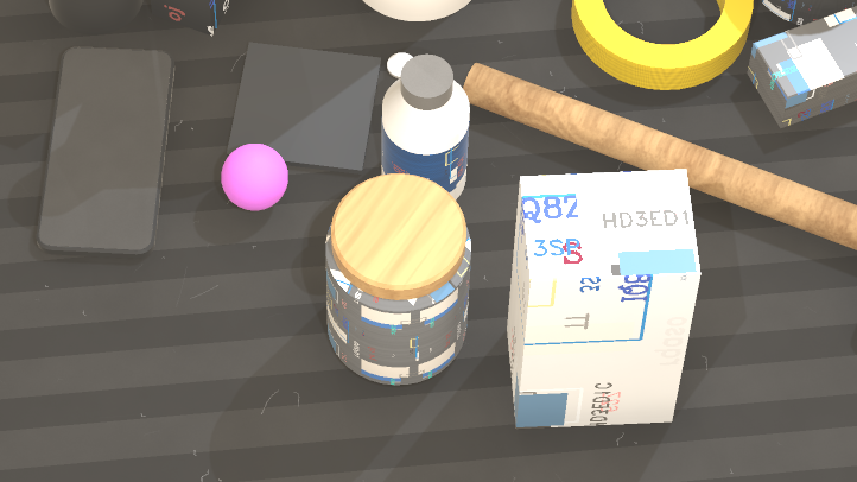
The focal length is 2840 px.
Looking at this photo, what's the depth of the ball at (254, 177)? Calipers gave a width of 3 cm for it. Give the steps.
Actual size = 3.0 cm (from the question)
Opposite edges: (221, 176), (287, 176)
Size in pixels = 287 - 221 = 66 px
Distance = focal length * actual size / size in pixels = 2840 * 3.0 / 66 = 129.1 cm
